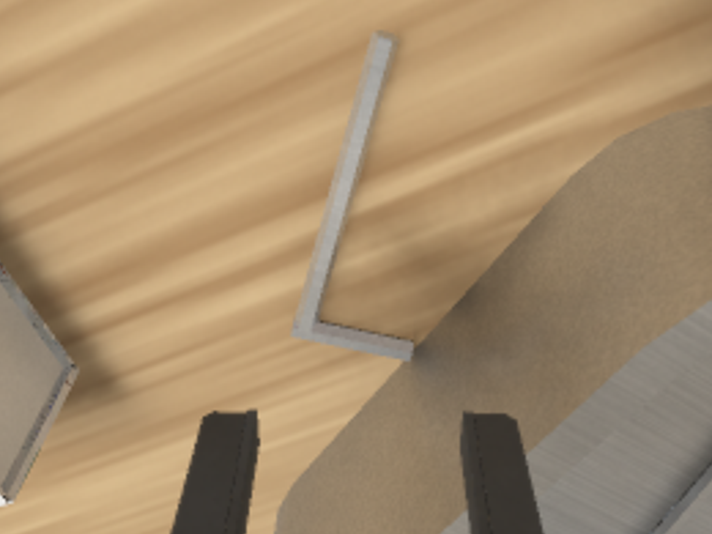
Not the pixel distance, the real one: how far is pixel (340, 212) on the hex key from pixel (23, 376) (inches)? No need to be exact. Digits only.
3

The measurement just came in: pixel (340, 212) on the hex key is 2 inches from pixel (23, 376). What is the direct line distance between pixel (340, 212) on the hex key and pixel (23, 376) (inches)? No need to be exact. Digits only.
2

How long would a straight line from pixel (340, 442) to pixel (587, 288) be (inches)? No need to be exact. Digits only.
2

